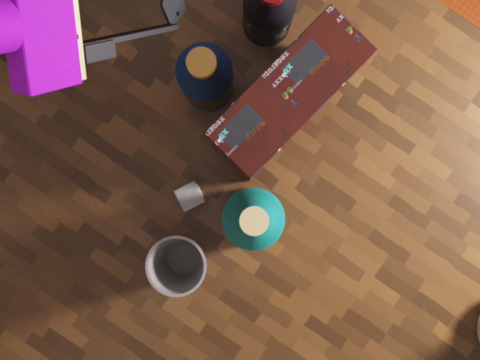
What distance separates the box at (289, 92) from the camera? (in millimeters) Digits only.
658
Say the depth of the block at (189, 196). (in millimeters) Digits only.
847
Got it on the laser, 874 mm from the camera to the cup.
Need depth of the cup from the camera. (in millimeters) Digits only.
874
